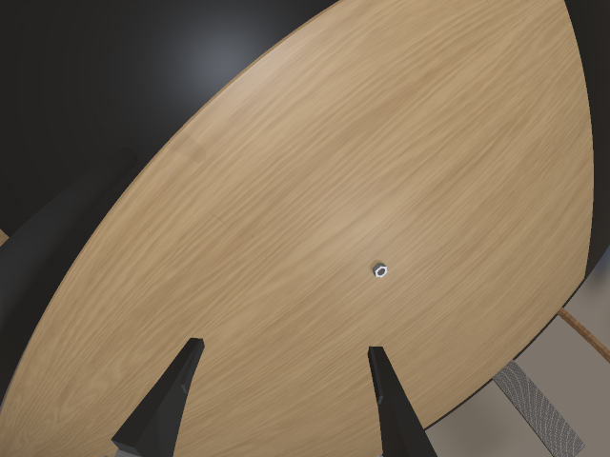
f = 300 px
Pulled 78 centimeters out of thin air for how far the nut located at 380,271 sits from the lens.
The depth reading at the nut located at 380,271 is 28.8 centimeters.
